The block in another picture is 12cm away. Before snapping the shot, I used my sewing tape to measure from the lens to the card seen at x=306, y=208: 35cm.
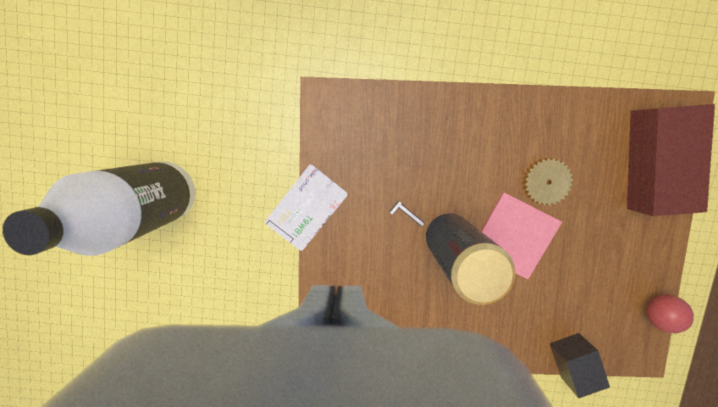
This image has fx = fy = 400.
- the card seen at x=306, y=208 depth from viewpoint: 35cm
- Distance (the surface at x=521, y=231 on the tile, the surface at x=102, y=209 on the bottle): 31.6cm
